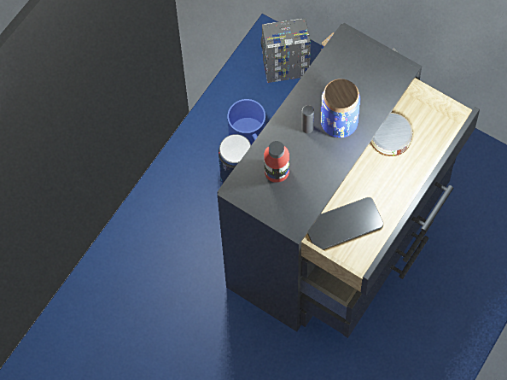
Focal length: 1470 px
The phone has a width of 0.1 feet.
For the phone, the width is 0.1 feet.
